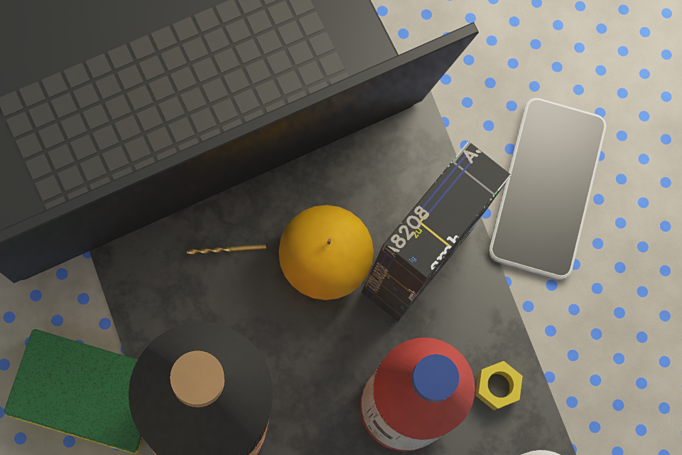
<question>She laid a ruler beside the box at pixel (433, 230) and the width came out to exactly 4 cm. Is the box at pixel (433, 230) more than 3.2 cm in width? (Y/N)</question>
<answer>Y</answer>
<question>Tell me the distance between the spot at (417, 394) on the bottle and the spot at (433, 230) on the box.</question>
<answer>Straight line: 11.1 cm.</answer>
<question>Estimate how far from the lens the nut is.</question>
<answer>The depth is 112.3 cm.</answer>
